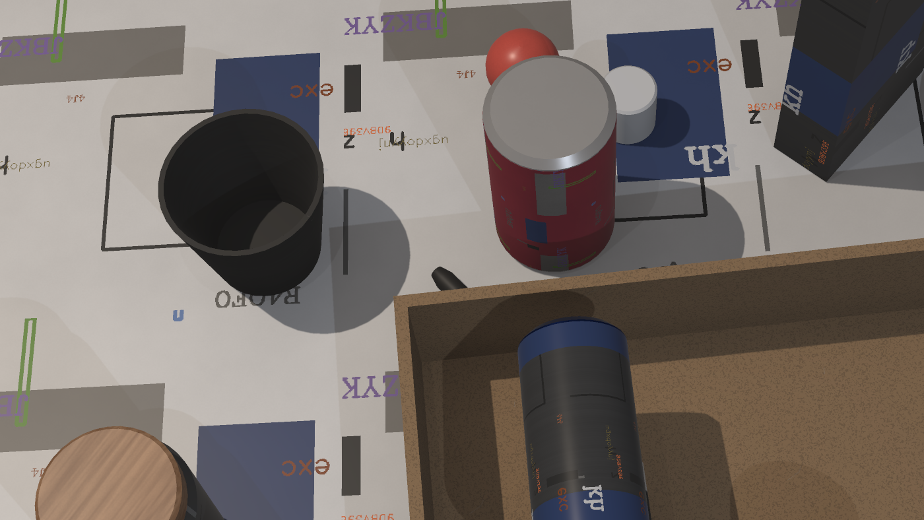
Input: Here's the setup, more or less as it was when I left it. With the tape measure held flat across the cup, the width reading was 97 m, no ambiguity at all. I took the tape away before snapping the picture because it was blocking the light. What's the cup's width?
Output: Roughly 97 mm. The 97 m figure must have the wrong number or unit.
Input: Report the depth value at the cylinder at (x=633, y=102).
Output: Around 907 mm
